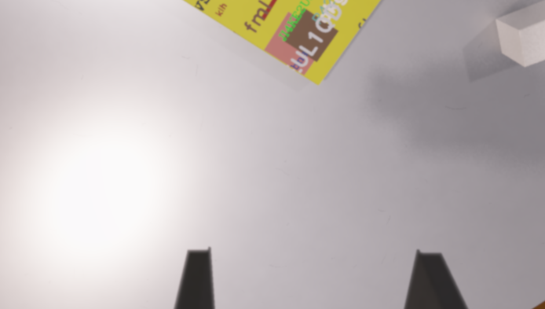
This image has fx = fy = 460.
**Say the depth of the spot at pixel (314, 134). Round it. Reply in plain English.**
The spot at pixel (314, 134) has a depth from the camera of 14 inches.

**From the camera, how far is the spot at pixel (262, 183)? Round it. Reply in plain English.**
Seen from the camera, the spot at pixel (262, 183) lies at a depth of 15 inches.

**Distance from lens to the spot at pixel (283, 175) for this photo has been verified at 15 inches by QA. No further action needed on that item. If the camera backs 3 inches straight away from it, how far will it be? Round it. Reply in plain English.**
Going by the figure you gave, it's 18 inches.

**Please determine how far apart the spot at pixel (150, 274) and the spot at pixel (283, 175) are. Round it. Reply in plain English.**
Straight-line distance, the spot at pixel (150, 274) to the spot at pixel (283, 175): 7 inches.

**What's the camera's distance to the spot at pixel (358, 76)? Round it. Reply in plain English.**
The range from the camera to the spot at pixel (358, 76) is 13 inches.

